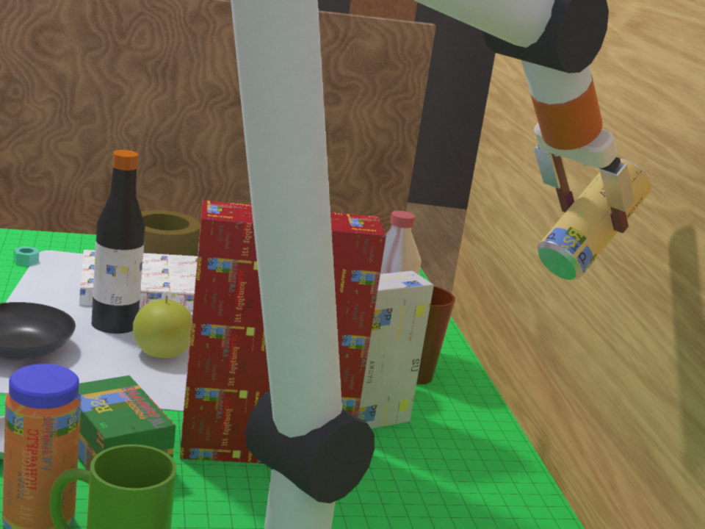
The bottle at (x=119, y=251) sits 134.1 cm from the camera.
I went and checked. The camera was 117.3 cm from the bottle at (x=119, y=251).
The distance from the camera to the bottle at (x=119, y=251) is 117.3 cm.
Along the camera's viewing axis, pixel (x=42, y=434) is 80.9 cm out.
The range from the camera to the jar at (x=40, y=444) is 81.2 cm.
